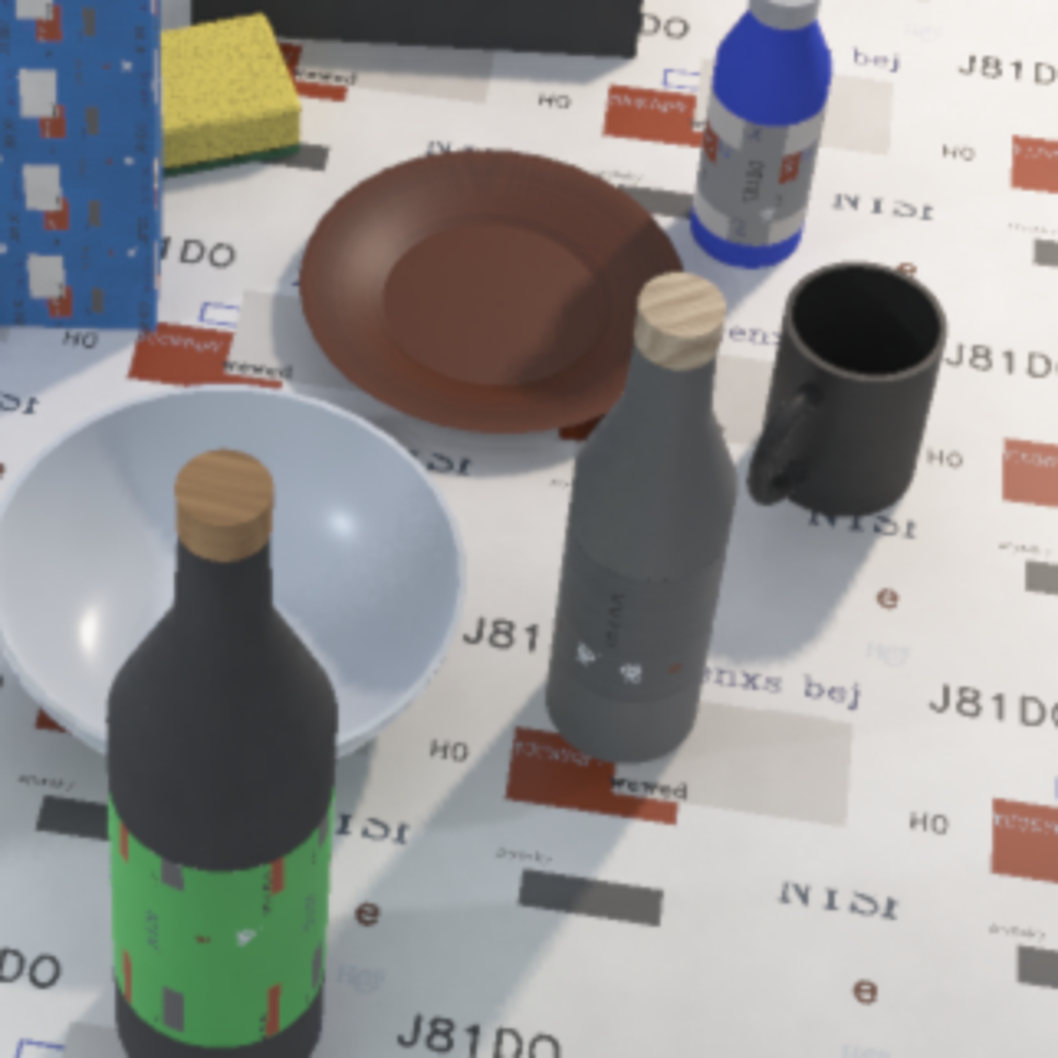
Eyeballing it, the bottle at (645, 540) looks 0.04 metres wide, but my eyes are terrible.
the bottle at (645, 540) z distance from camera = 1.22 metres.
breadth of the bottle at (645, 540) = 0.06 metres.
